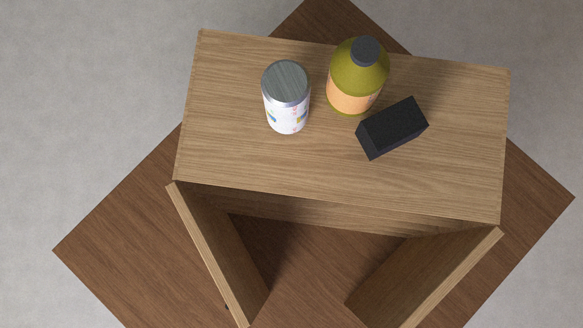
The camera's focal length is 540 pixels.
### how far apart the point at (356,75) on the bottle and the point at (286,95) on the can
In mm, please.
Approximately 80 millimeters

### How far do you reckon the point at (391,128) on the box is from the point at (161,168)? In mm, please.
Approximately 739 millimeters

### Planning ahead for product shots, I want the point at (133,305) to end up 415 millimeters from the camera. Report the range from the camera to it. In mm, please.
Approximately 1181 millimeters

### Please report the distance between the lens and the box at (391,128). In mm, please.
Approximately 623 millimeters

